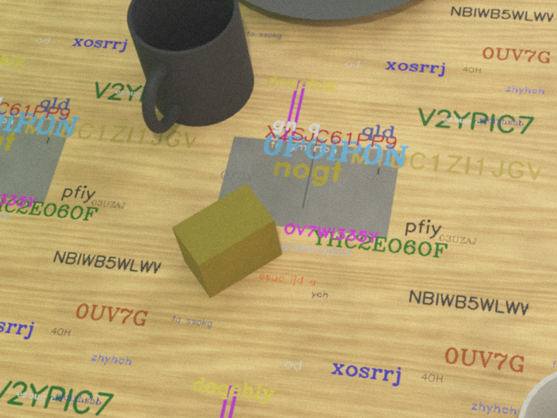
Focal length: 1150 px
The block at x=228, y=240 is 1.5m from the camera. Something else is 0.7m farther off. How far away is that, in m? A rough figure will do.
That would be 2.2m.
